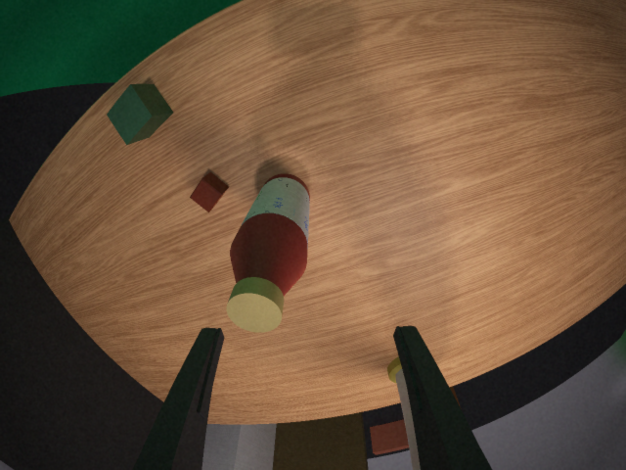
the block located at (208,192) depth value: 25.1 centimetres
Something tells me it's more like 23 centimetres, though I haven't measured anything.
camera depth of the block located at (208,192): 25.1 centimetres
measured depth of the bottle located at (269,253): 15.2 centimetres
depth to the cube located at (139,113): 19.3 centimetres
